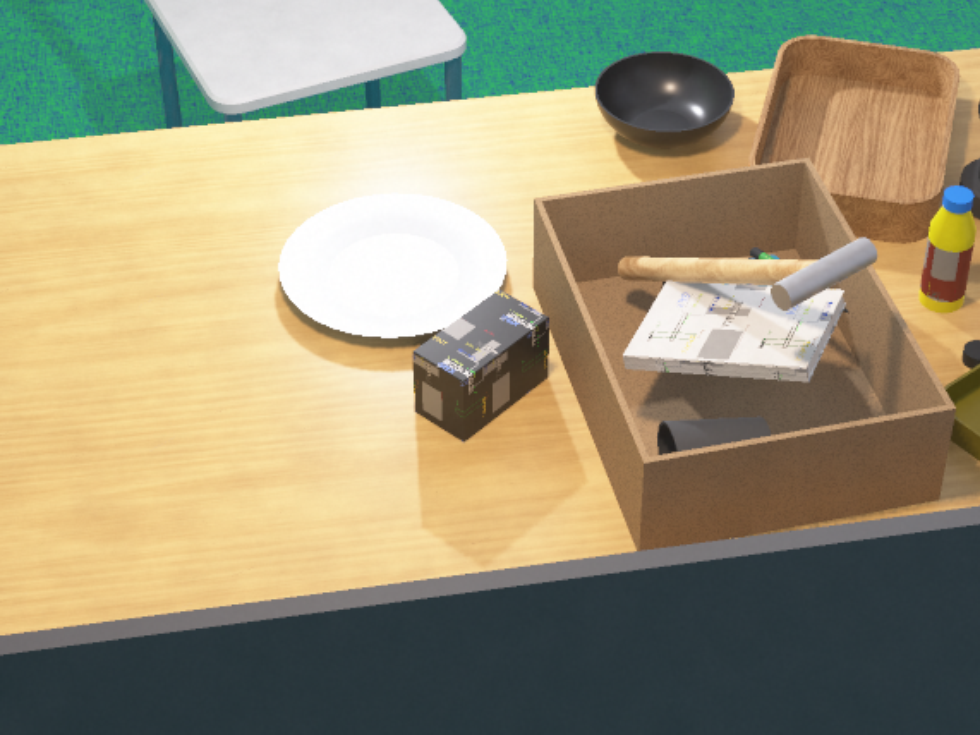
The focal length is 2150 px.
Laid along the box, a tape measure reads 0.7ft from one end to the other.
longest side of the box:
0.7ft
